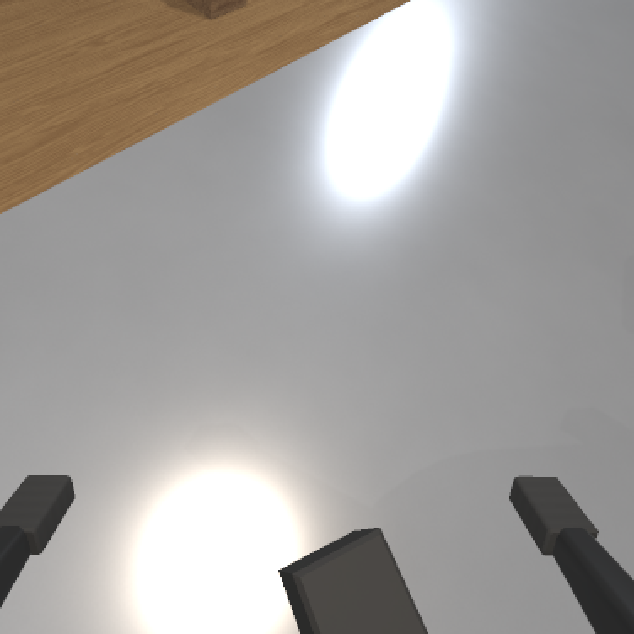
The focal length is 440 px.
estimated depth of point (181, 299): 16.3 cm
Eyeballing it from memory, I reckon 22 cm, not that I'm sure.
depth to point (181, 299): 16.3 cm
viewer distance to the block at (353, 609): 10.8 cm
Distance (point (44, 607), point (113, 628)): 1.9 cm
